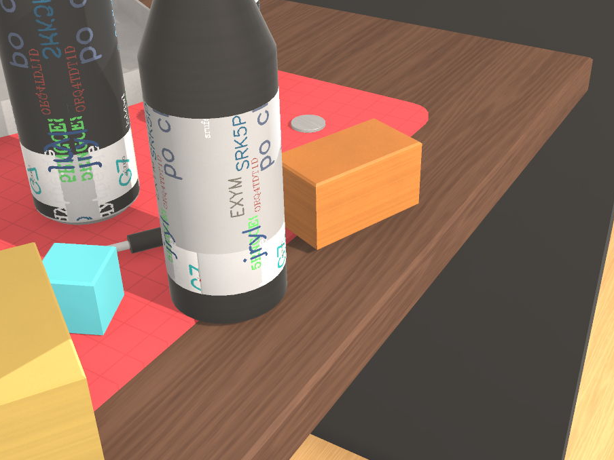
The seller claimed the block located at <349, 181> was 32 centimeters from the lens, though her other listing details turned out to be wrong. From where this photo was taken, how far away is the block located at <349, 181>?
39.6 centimeters.

